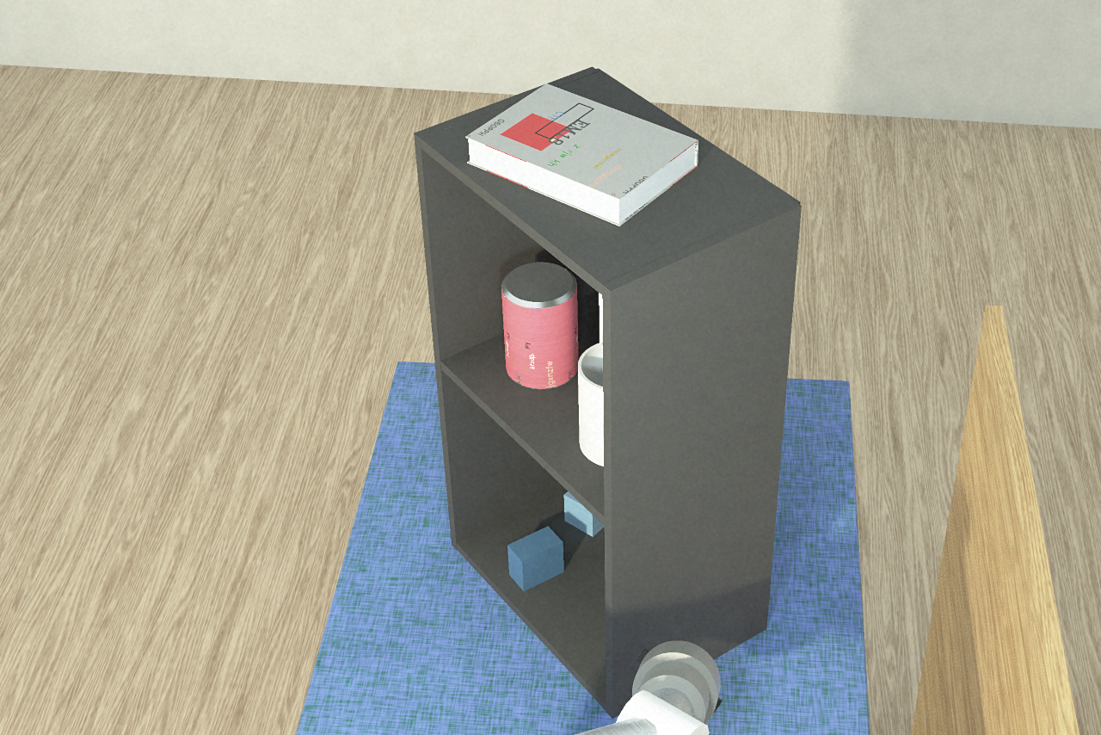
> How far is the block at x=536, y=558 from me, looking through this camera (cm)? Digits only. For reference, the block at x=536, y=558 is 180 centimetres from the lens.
180
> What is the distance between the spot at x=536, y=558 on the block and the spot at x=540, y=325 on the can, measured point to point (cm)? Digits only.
31
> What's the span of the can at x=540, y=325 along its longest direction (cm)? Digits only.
13
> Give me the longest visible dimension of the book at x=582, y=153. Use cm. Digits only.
18
